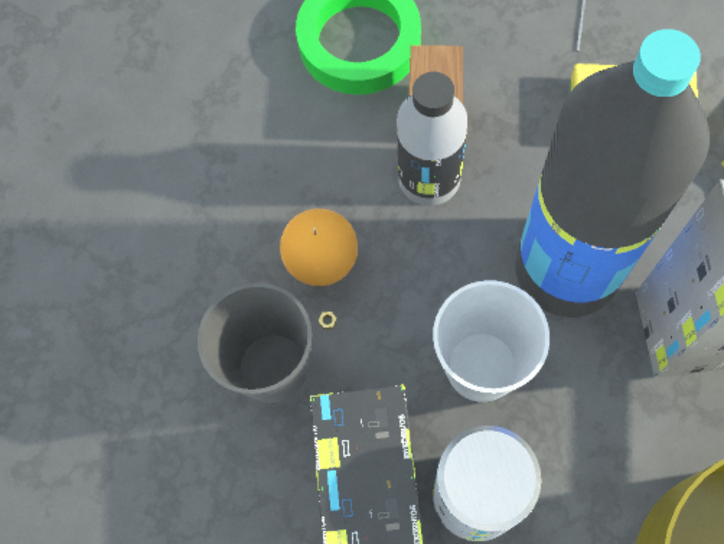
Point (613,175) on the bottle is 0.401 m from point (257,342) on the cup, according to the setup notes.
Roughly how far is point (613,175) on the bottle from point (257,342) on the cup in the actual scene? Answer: I'll go with the given 0.401 m.
